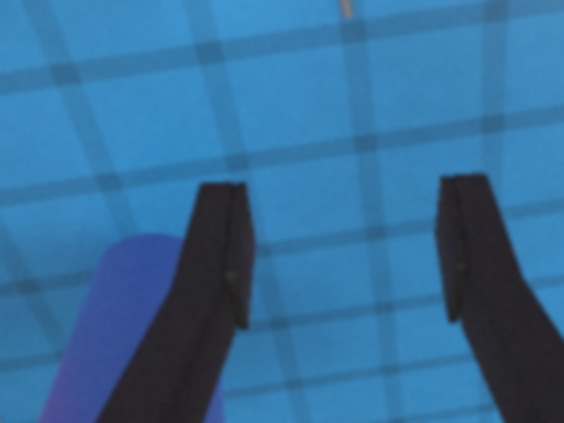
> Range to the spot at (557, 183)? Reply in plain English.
Roughly 29.4 centimetres from the viewpoint.
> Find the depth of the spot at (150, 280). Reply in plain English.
28.2 centimetres from the camera.
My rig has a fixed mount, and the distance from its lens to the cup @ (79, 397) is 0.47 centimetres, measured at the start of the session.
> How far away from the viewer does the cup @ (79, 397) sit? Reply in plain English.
That 0.47 centimetres doesn't fit this picture. I'd estimate 24.4 centimetres.
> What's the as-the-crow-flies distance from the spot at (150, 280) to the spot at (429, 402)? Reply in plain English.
Around 19.8 centimetres, point to point.
